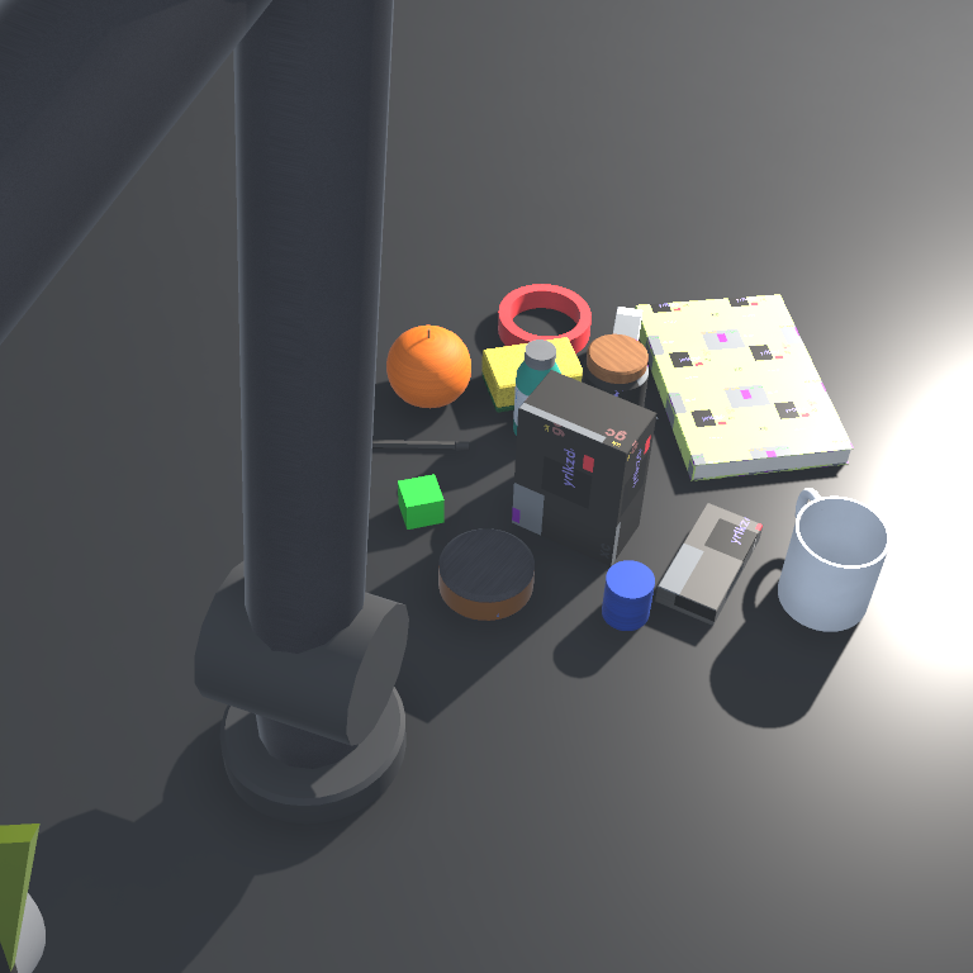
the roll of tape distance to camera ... 152 cm
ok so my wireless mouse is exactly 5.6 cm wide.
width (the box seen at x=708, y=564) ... 6 cm
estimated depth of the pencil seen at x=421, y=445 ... 136 cm
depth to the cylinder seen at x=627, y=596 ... 120 cm
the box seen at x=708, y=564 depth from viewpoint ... 127 cm
